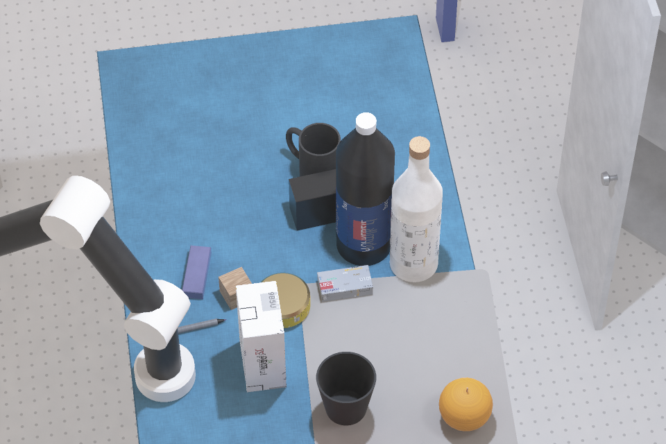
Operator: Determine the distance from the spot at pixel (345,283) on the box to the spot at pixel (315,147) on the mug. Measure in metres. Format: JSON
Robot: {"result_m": 0.26}
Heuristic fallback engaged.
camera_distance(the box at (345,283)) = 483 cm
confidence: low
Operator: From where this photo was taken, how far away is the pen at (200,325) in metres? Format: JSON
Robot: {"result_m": 3.17}
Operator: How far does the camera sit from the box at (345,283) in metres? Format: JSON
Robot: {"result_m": 3.2}
